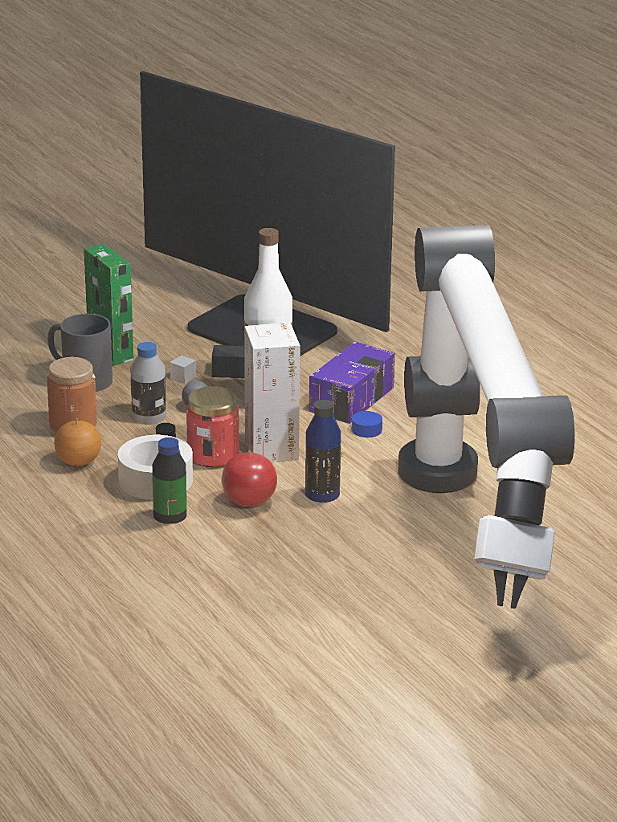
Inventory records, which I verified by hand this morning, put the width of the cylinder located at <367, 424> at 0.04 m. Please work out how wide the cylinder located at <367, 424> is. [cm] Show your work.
Physical size: about 4.0 cm, as given
No estimate is needed, so the answer is 4.0 cm.
